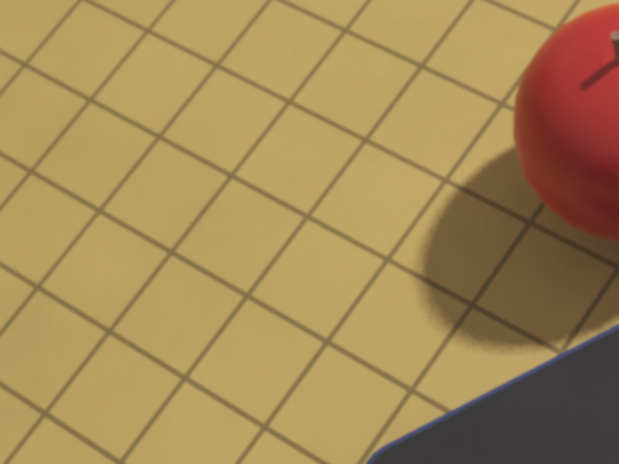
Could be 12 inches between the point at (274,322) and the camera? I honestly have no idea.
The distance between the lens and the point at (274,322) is 18 inches.
